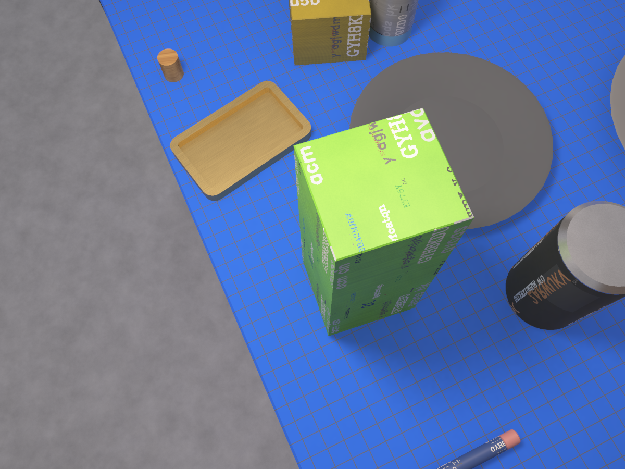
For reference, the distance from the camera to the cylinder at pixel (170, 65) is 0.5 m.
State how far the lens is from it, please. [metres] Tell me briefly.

Depth: 0.5 m.

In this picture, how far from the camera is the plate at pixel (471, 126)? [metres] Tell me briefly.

0.5 m.

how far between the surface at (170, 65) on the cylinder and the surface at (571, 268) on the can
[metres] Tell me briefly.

0.36 m

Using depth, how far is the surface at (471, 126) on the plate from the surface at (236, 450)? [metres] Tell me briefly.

Straight line: 0.92 m.

